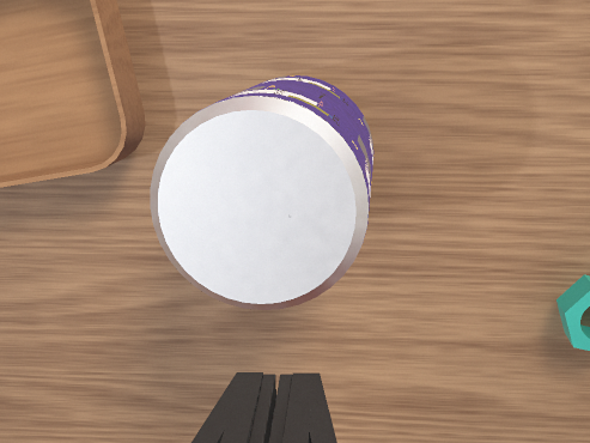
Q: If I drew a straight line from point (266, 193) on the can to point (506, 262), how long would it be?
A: ~160 mm
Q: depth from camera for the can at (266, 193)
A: ~221 mm
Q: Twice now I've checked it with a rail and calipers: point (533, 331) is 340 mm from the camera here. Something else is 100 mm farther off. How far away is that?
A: 440 mm
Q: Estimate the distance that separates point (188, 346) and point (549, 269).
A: ~192 mm
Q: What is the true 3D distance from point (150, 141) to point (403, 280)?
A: ~145 mm
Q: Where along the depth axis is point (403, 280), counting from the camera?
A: ~342 mm
